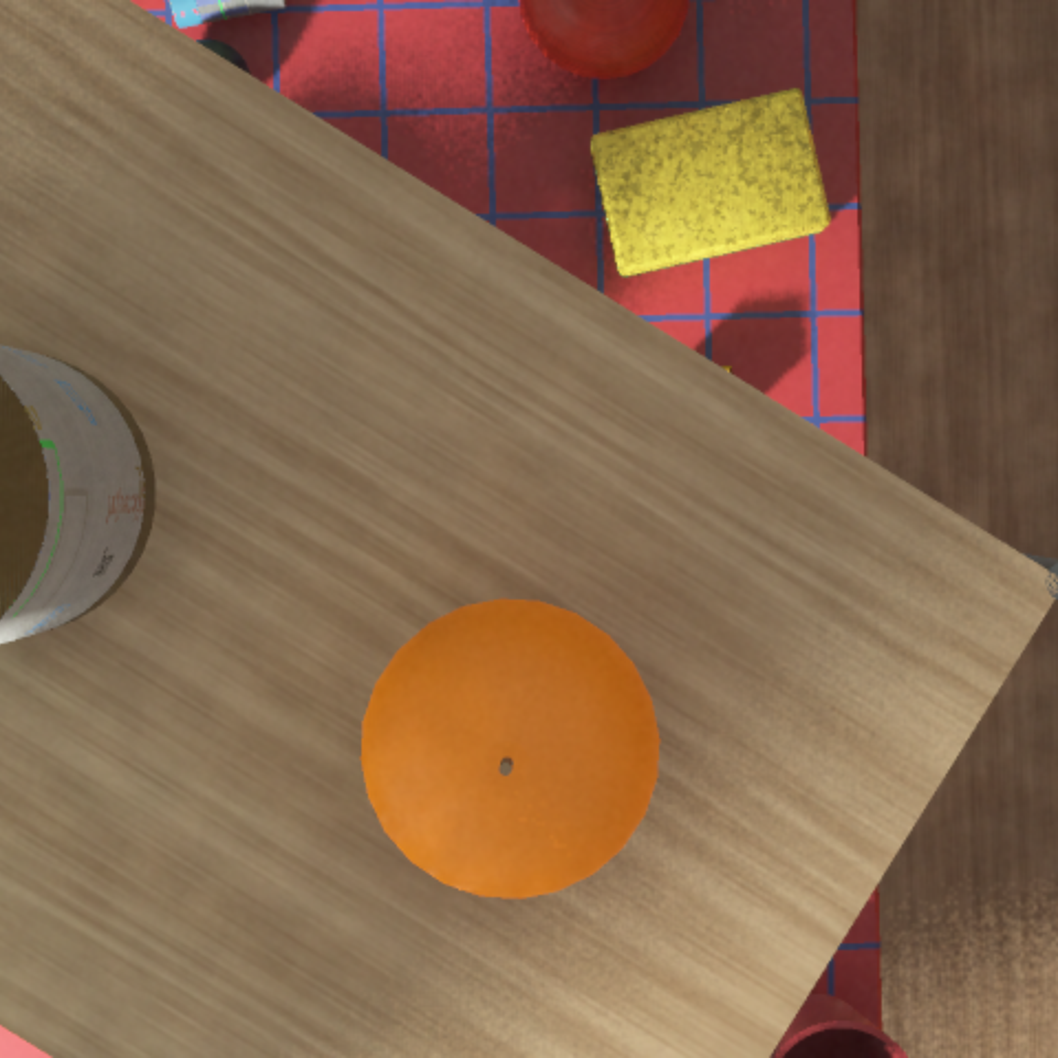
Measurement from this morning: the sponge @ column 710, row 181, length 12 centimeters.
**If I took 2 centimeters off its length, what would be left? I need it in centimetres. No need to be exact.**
10 centimeters

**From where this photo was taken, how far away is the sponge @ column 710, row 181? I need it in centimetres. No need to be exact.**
about 139 centimeters

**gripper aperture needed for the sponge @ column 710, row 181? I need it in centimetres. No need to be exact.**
about 8 centimeters

